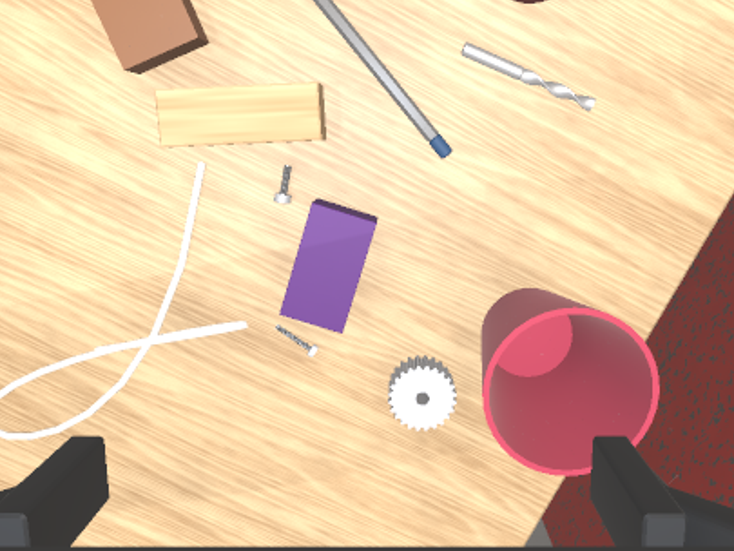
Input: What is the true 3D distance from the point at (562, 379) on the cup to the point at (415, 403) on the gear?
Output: 8.6 centimetres
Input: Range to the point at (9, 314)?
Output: 44.1 centimetres
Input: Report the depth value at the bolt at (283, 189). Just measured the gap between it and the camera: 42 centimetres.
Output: 42 centimetres
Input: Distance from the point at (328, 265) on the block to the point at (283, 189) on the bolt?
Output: 5.5 centimetres
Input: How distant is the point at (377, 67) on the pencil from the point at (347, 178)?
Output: 6.4 centimetres
